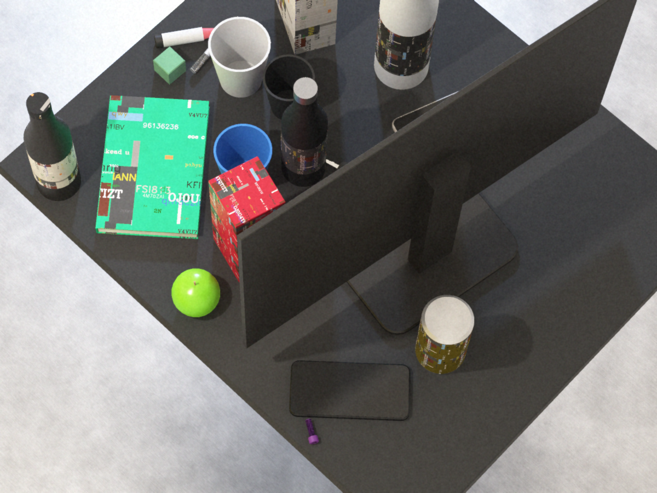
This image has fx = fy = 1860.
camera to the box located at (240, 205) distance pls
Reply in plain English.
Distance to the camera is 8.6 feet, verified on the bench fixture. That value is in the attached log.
You said it's 8.6 feet.
